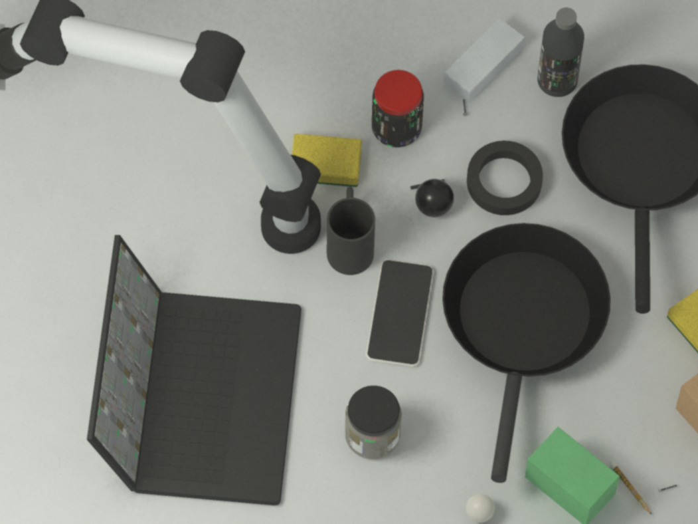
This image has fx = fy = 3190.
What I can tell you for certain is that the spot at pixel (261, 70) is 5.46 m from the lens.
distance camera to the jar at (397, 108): 5.28 m
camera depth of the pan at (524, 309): 5.27 m
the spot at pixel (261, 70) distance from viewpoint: 5.46 m
